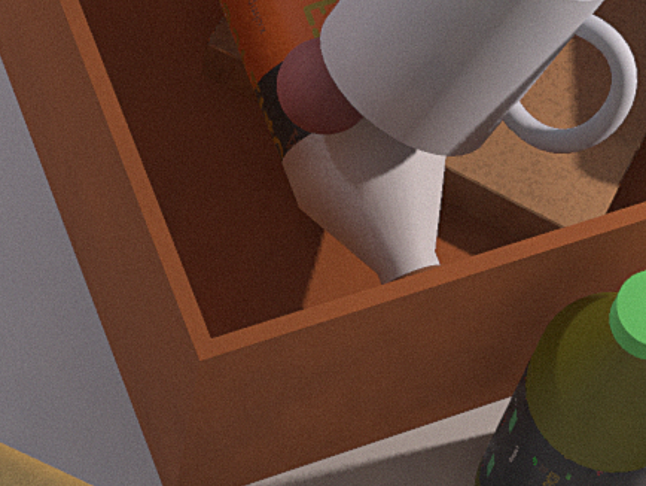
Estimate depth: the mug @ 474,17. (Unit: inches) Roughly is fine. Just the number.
41
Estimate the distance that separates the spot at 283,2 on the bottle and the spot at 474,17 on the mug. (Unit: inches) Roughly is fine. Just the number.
5
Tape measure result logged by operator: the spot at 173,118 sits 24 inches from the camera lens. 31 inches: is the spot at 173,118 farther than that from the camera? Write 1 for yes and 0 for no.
0
